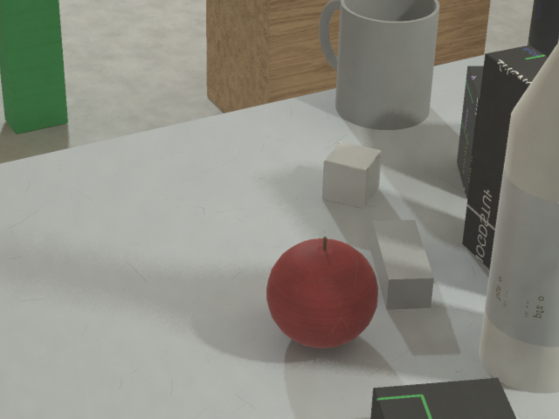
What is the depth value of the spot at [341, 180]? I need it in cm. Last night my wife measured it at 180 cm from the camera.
180 cm.

